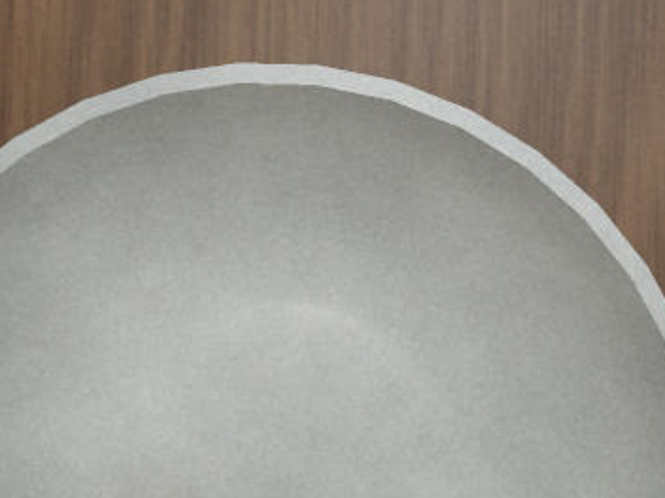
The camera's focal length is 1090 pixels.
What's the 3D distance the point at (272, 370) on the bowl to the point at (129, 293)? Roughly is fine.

1 in

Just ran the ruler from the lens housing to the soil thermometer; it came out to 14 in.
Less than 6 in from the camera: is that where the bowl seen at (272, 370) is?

No

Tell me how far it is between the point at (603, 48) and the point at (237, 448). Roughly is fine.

4 in

